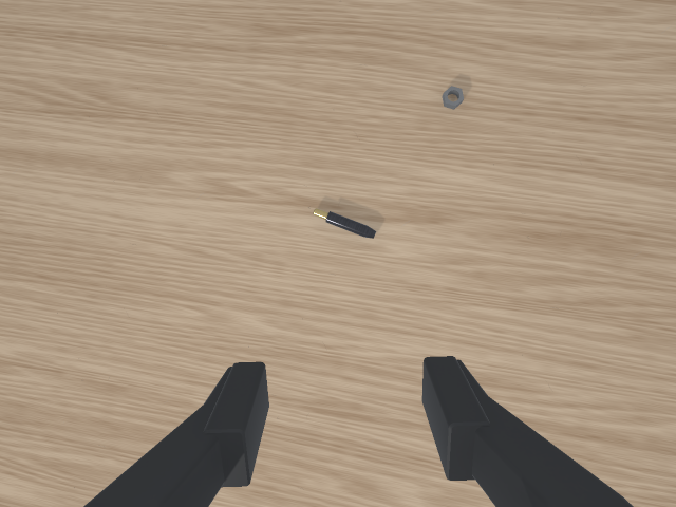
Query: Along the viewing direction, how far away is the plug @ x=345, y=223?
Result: ~11.2 inches
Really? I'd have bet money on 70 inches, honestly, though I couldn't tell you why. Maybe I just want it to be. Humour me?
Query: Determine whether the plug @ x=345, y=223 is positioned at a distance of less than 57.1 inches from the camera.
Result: yep
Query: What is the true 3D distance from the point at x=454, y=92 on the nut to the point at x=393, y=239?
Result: ~4.4 inches
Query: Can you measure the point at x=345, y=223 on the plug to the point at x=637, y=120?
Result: ~8.3 inches
